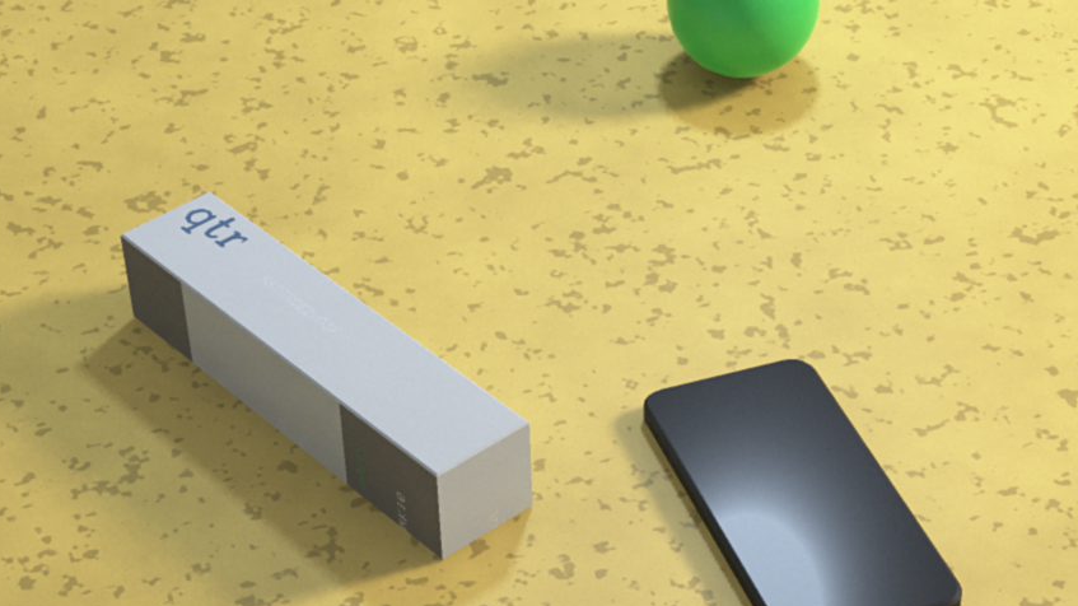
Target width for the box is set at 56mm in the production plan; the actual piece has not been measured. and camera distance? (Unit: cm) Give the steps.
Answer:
Real size ≈ 5.5 cm
Edges: (279, 429), (372, 311)
Size in pixels = √((372 - 279)² + (429 - 311)²) = 150 px
Focal length ≈ 2550 px
Distance = focal length × real size / size in pixels = 2550 × 5.5 / 150 = 93.5 cm
